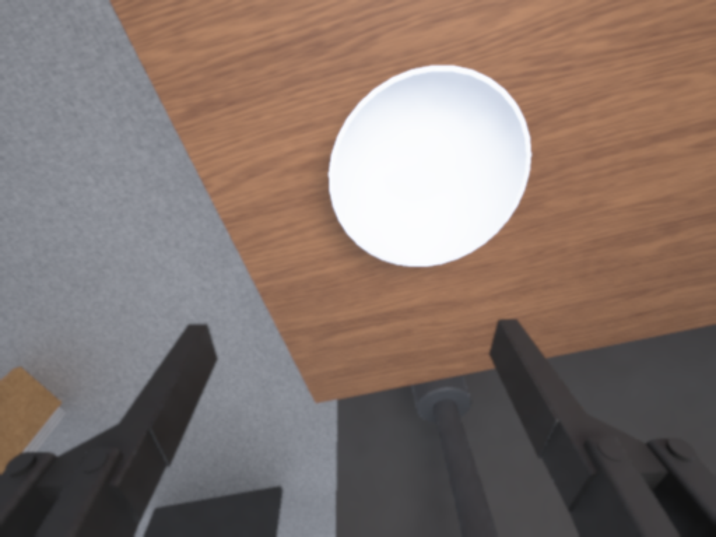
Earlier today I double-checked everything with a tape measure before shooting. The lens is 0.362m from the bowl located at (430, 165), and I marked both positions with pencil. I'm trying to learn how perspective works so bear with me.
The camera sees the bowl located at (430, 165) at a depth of 0.362m.
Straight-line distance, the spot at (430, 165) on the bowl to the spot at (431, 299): 0.183m.
